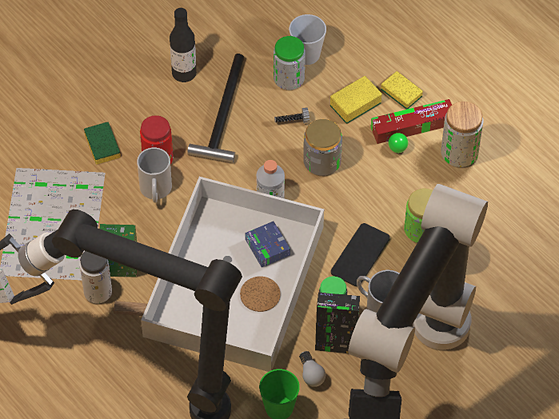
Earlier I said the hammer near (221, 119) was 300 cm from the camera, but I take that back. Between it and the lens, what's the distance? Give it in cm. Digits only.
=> 482
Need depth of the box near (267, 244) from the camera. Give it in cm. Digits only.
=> 462
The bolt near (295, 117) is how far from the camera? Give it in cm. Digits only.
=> 483
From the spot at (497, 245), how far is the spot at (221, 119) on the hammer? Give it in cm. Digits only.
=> 72
